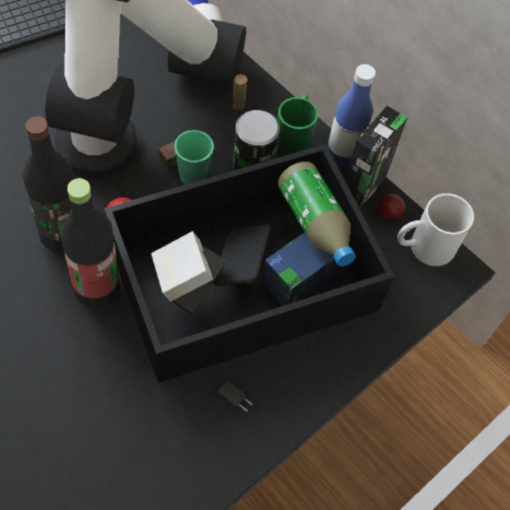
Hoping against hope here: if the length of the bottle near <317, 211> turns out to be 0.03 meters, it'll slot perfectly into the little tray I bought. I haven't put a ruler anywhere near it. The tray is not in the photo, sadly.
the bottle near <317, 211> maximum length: 0.19 meters.
